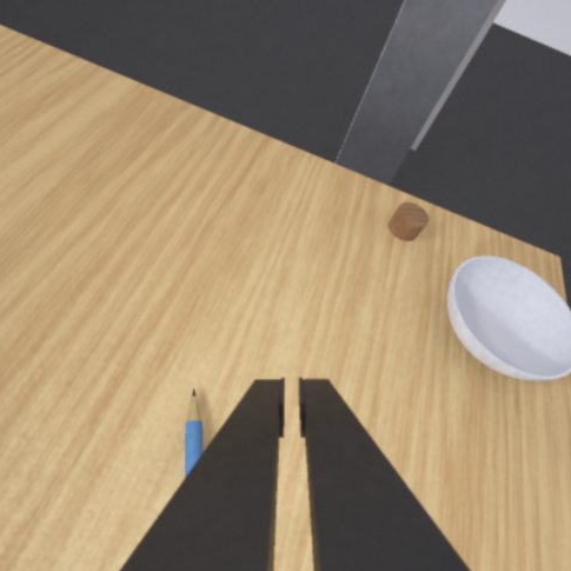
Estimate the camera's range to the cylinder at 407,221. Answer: 51.7 cm
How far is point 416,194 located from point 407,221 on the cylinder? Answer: 167 cm
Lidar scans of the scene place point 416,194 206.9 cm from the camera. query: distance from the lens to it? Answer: 206.9 cm
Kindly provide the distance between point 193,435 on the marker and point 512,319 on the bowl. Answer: 39.6 cm
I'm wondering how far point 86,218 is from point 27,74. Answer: 25.9 cm
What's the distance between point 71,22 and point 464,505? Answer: 269.4 cm
